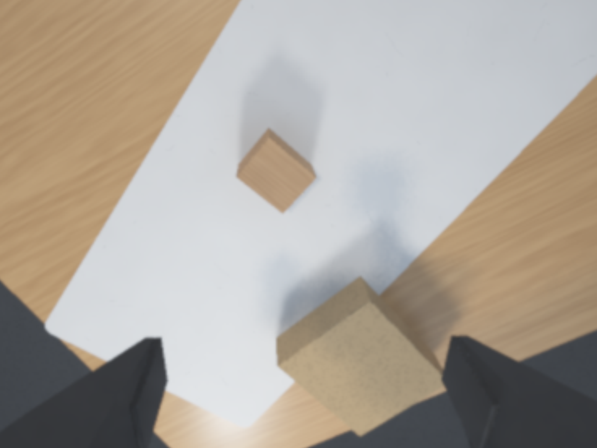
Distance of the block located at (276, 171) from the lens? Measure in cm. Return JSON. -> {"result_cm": 31.2}
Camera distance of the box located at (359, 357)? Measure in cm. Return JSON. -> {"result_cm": 37.8}
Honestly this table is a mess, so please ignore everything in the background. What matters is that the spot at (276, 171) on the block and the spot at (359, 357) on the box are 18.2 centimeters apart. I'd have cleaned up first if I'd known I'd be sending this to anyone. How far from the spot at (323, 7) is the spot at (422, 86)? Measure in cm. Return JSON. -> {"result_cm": 9.1}
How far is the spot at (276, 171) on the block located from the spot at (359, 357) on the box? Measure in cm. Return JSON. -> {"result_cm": 18.2}
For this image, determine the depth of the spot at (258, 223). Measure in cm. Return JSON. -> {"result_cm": 36.3}
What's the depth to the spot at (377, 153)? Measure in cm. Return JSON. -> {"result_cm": 34.8}
